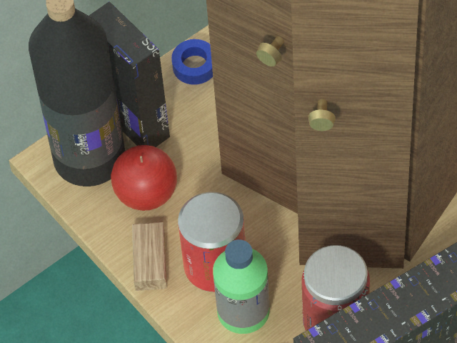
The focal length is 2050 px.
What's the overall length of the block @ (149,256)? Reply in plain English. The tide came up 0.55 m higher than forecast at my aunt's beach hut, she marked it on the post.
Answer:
That's around 0.08 m.
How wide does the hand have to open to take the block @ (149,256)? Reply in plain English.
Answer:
Maybe 0.04 m.
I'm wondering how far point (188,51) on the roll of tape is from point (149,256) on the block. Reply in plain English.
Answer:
They're about 0.3 m apart.
